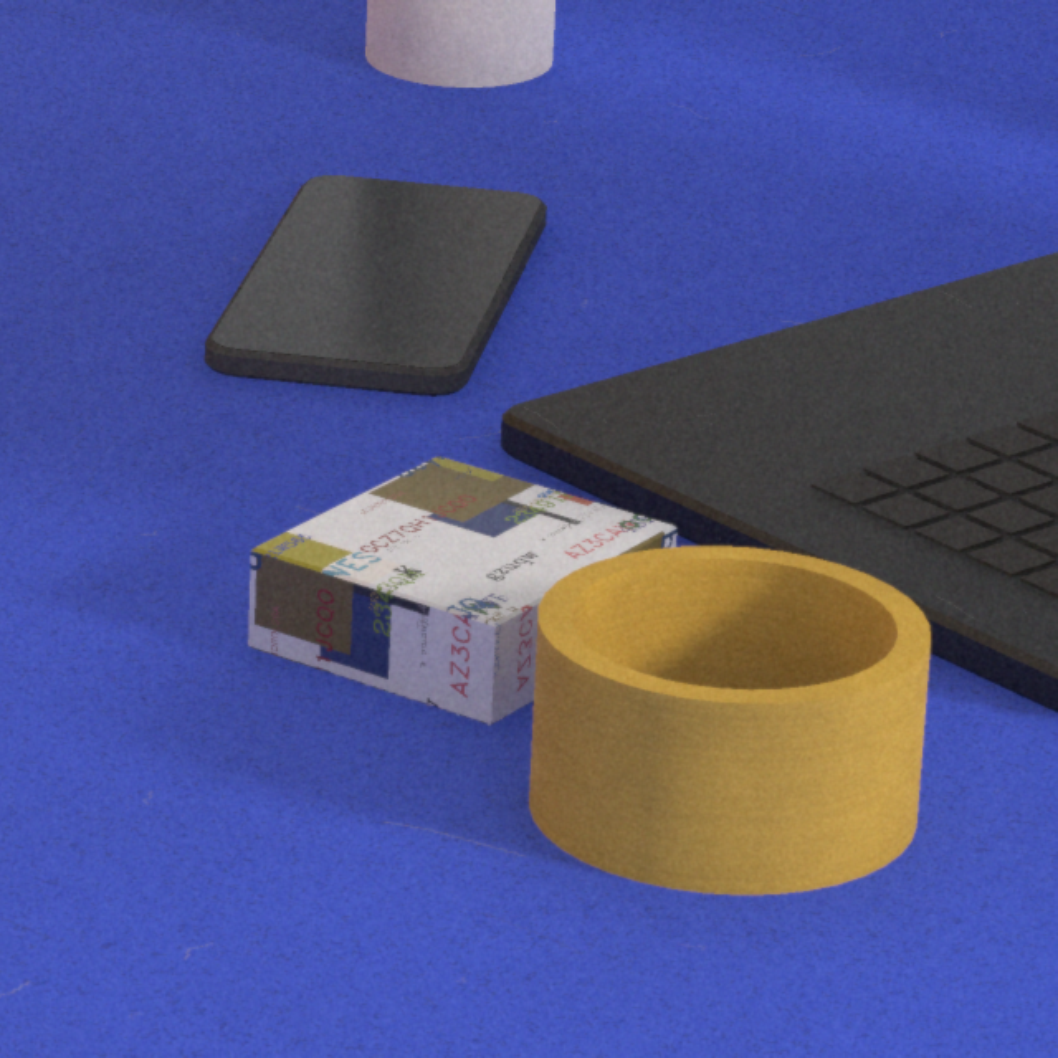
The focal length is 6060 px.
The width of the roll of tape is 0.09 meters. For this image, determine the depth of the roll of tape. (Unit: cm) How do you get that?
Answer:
Physical size ≈ 9.0 cm, as given
Edges: (534, 710), (922, 730)
Size in pixels = √((922 - 534)² + (730 - 710)²) = 389 px
Distance = focal length · physical size / size in pixels = 6060 · 9.0 / 389 = 140.2 cm
